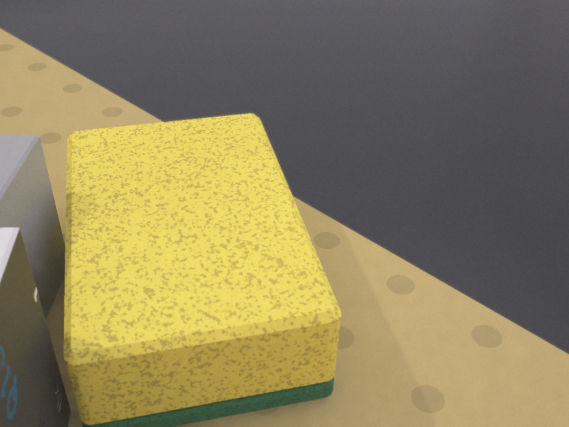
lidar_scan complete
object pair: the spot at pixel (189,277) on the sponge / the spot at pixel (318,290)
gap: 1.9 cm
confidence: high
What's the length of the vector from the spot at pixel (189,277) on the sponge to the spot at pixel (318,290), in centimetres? 1.9
